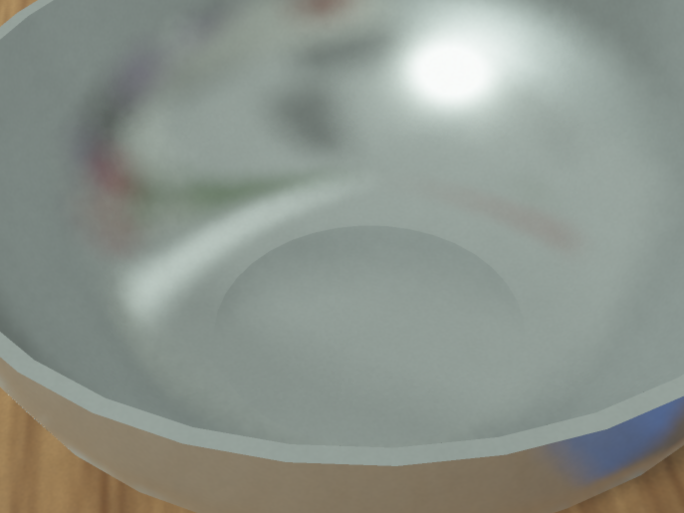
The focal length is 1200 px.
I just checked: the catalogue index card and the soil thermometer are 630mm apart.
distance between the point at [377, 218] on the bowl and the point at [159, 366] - 66mm.
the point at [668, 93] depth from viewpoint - 256mm.
